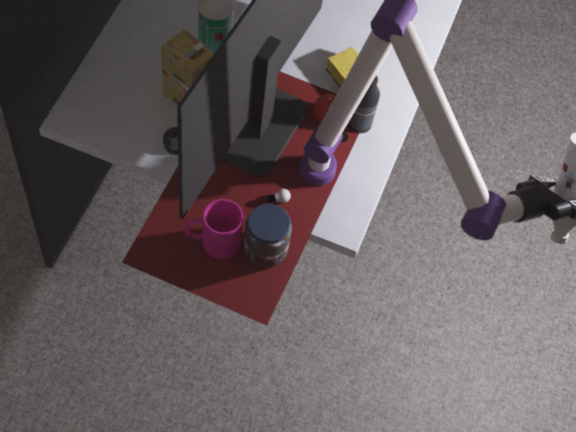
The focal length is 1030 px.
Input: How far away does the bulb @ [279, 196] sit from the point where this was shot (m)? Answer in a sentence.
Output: Seen from the camera, the bulb @ [279, 196] lies at a depth of 2.09 meters.
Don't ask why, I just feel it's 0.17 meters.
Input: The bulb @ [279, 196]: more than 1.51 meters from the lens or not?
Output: yes
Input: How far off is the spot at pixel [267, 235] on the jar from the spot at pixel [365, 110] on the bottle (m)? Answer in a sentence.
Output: As the crow flies, the spot at pixel [365, 110] on the bottle to the spot at pixel [267, 235] on the jar is 0.38 meters.
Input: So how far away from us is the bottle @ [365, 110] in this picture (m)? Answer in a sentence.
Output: The distance from the camera to the bottle @ [365, 110] is 2.13 meters.
